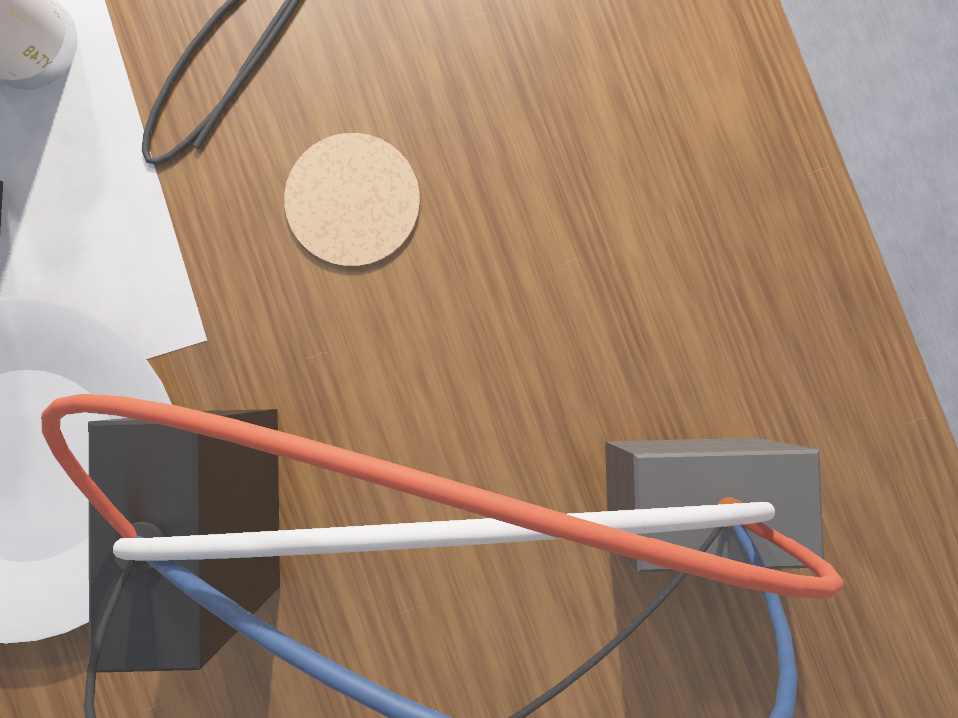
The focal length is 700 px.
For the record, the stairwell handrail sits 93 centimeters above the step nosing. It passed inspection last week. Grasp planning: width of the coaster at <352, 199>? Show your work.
Depth: about 47.8 cm
Edge pixels: (284, 199), (419, 199)
Span in the image = 419 - 284 = 135 px
Real span = depth * span in the image / focal length = 47.8 * 135 / 700 = 9.2 cm
